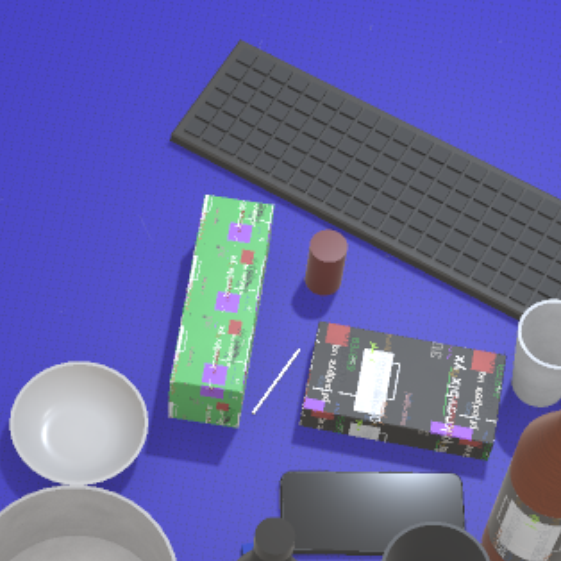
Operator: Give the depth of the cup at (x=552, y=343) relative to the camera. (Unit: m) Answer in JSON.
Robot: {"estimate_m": 1.8}
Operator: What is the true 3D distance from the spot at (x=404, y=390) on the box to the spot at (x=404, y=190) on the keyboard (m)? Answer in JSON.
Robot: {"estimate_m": 0.22}
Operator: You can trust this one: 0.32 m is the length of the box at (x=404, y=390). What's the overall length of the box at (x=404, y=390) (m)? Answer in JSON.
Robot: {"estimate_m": 0.32}
